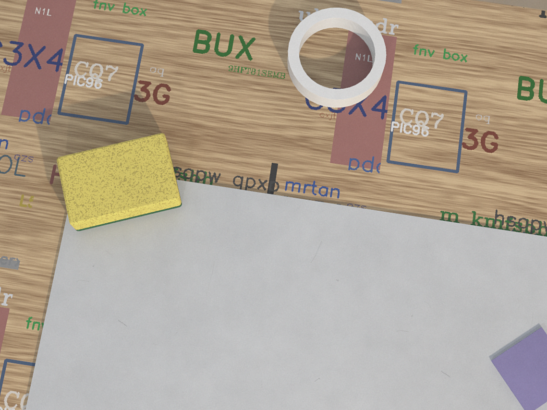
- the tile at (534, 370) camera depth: 88 centimeters
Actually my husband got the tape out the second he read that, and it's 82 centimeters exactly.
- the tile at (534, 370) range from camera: 82 centimeters
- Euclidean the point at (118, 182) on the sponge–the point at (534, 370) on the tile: 40 centimeters
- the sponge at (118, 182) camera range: 83 centimeters
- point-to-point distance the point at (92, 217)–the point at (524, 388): 41 centimeters
